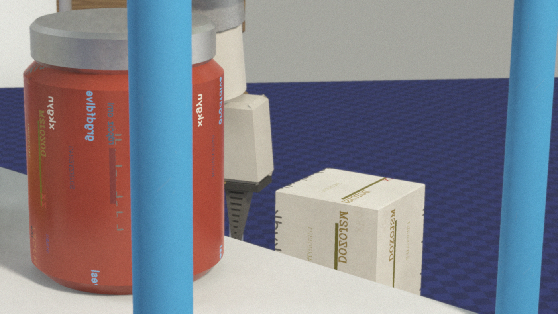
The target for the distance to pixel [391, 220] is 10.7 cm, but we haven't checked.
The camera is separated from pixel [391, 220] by 77.4 cm.
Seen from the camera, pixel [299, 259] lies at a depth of 51.1 cm.
